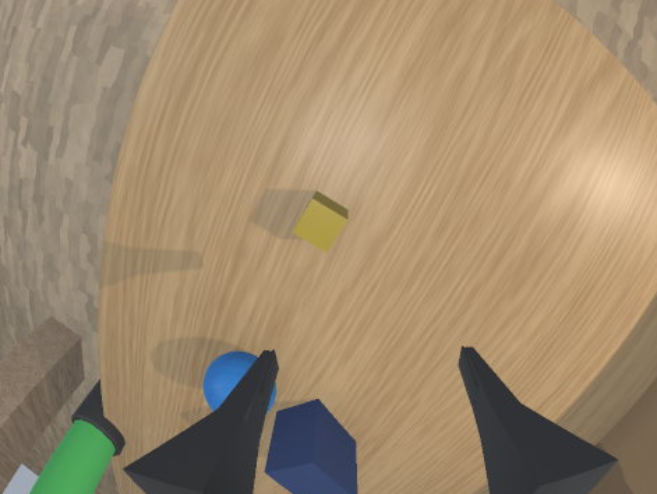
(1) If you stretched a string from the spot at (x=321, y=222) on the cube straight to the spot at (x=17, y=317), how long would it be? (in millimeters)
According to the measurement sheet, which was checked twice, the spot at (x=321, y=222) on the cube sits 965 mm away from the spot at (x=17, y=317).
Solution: 965 mm
